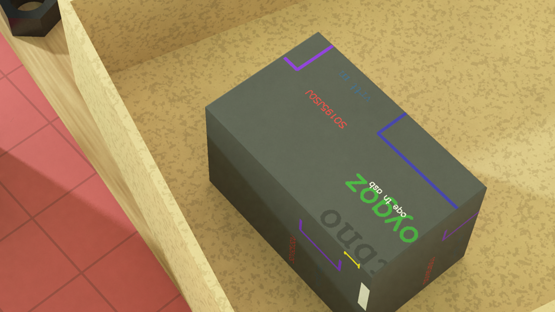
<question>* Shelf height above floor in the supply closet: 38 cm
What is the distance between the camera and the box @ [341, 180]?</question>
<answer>53.3 cm.</answer>
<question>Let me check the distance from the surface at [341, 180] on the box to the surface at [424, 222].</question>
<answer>4.4 cm.</answer>
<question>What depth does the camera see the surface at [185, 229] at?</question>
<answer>51.7 cm.</answer>
